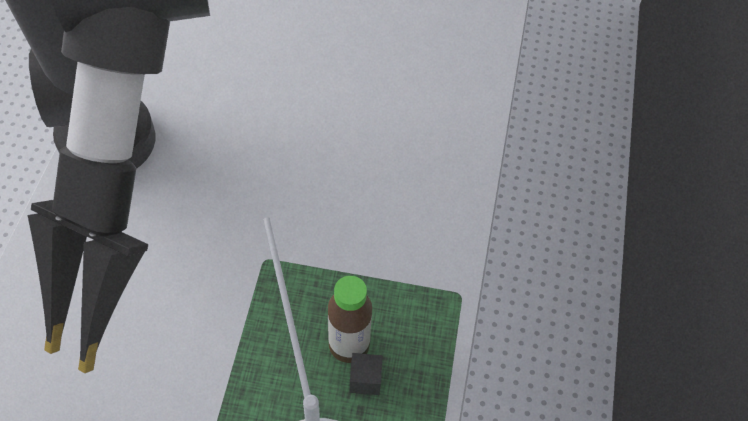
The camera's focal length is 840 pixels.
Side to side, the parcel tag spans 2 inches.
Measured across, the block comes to 1.2 inches.
